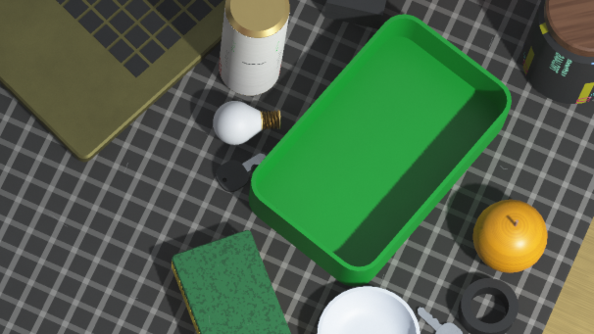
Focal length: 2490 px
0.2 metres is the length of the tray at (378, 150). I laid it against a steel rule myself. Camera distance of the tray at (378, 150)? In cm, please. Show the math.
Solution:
Actual span ≈ 20.0 cm (as stated)
Endpoints: (295, 245), (462, 52)
Span in pixels = √((462 − 295)² + (245 − 52)²) = 255 px
Distance = focal length × actual span ÷ span in pixels = 2490 × 20.0 ÷ 255 = 195.3 cm
